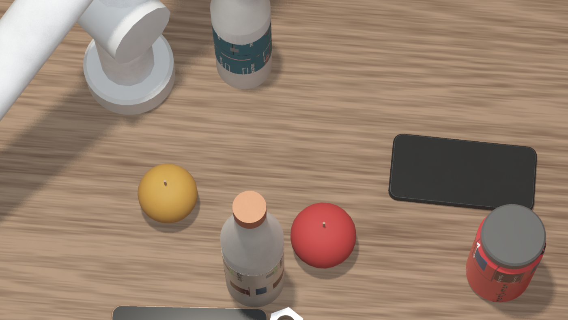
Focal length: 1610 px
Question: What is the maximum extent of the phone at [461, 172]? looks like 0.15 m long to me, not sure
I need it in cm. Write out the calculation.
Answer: Distance ≈ 167.3 cm
Edge pixels: (390, 166), (535, 181)
Size in the image = sqrt((535 - 390)^2 + (181 - 166)^2) = 146 px
Actual size = distance * size in the image / focal length = 167.3 * 146 / 1610 = 15.2 cm
